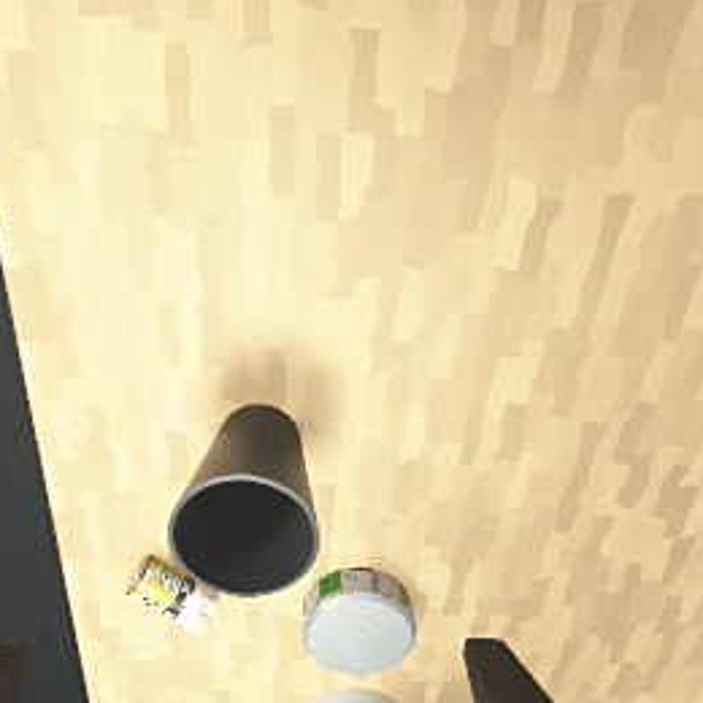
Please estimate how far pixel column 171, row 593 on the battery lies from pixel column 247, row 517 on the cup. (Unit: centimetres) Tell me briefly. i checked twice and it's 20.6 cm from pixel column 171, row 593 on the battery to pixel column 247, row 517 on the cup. Straight line: 20.6 cm.
